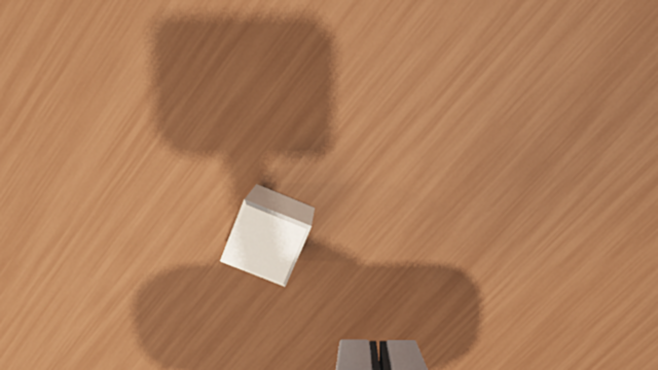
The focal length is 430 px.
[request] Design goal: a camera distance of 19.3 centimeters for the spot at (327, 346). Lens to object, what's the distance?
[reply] ~17.1 centimeters
